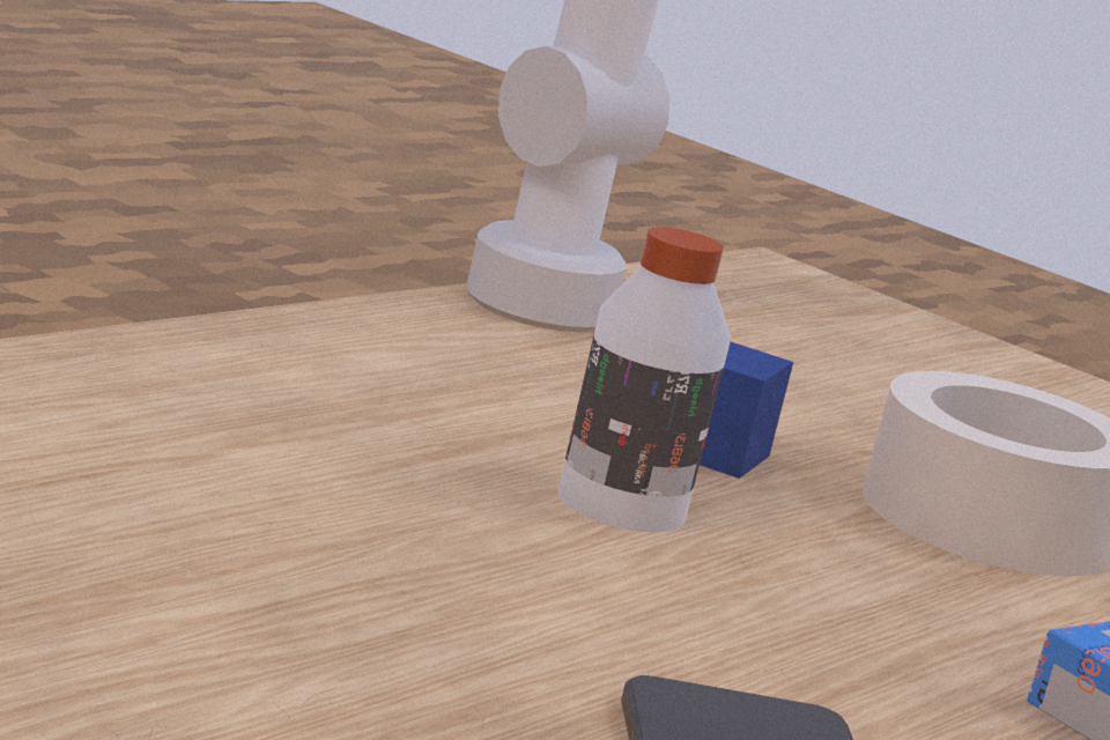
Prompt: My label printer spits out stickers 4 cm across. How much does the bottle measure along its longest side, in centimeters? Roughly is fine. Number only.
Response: 12

